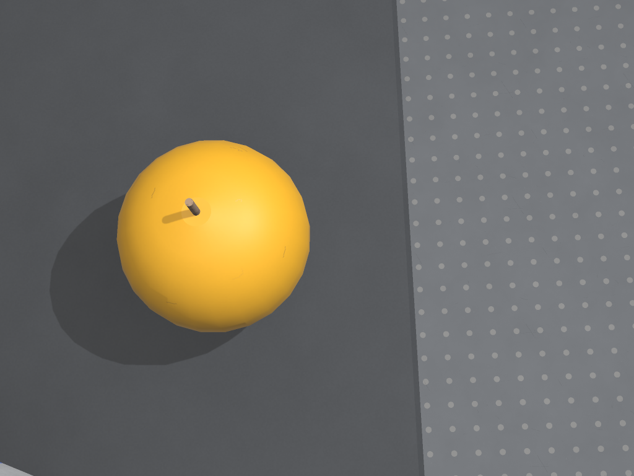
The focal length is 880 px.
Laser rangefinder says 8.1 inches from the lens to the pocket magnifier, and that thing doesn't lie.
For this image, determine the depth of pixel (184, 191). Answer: About 10.7 inches
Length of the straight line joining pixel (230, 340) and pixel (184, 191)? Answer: About 2.8 inches
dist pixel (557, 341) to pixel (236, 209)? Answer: About 36.7 inches
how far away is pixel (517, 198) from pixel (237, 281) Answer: About 37.7 inches
